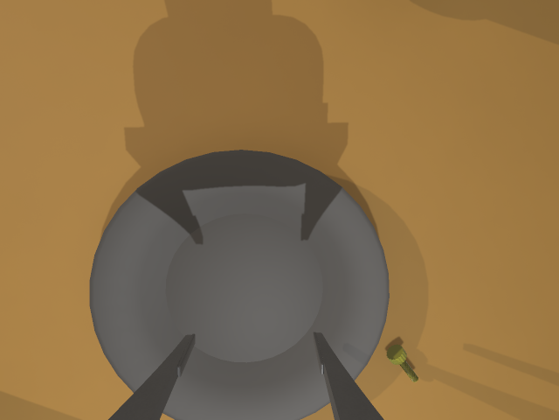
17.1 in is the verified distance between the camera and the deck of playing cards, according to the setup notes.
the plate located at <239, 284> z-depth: 8.7 in
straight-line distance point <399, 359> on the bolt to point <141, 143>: 9.8 in
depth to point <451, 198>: 8.9 in
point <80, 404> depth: 9.1 in
